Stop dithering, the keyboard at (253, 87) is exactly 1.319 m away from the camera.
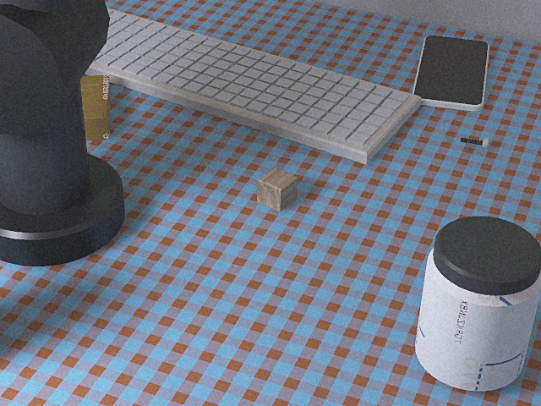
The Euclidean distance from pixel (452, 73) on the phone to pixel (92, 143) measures 0.5 m.
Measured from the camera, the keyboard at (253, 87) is 1.319 m away.
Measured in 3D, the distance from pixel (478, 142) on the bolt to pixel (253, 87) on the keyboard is 0.296 m.
